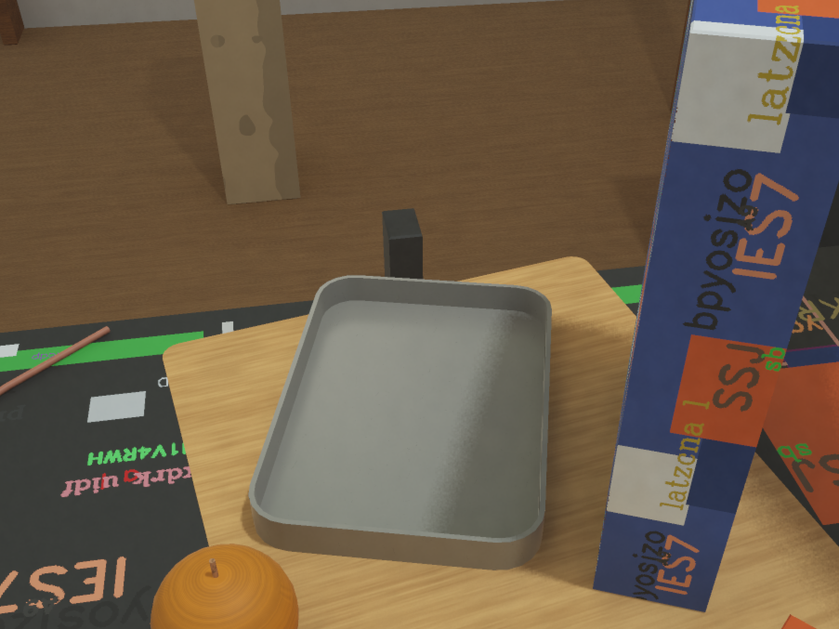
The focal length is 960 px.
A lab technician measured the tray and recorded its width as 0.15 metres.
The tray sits 0.537 metres from the camera.
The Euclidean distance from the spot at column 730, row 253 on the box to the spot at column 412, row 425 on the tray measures 0.251 metres.
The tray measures 0.15 metres across.
